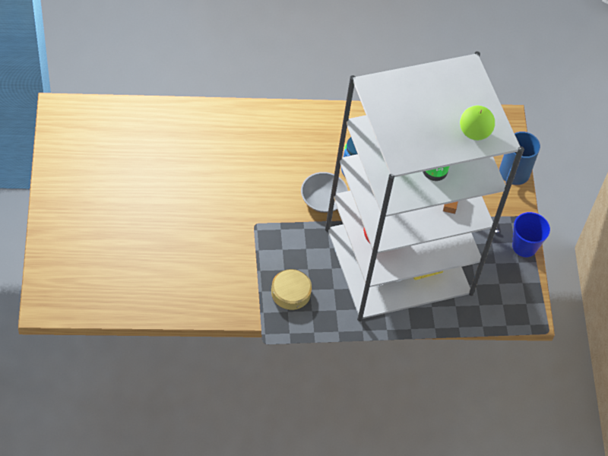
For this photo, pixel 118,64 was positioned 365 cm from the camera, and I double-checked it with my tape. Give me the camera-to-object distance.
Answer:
365 cm, going by the figure you gave.
